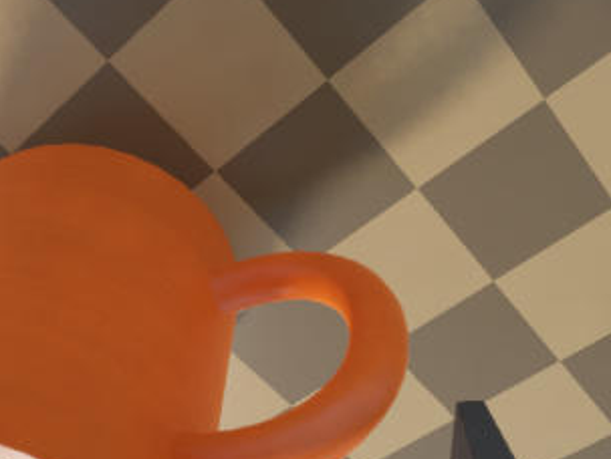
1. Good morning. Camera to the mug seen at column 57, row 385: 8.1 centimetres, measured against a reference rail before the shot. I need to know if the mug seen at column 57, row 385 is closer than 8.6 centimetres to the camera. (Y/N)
Y
